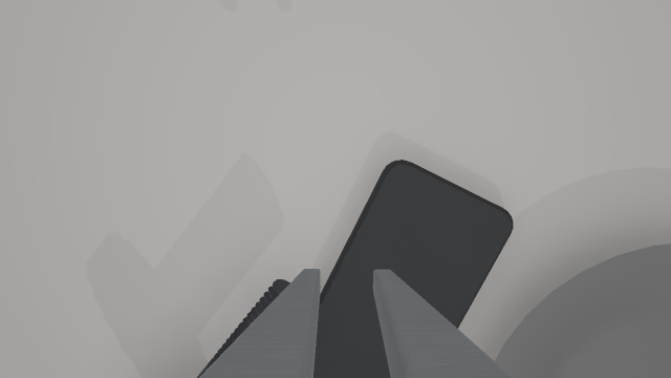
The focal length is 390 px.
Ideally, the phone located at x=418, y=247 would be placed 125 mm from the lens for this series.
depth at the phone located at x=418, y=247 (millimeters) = 191
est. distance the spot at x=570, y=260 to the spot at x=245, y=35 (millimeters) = 196
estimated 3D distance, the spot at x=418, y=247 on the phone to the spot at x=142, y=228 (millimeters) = 138
